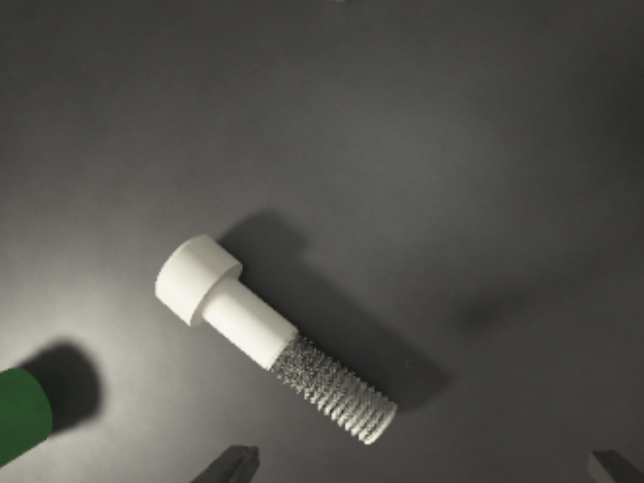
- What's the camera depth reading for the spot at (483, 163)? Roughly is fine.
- about 18 centimetres
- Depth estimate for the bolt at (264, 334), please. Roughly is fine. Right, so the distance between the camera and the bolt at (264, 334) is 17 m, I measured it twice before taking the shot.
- It looks closer to 17 centimetres, so I'd double-check that 17 m.
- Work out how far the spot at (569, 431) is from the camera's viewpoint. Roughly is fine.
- about 17 centimetres
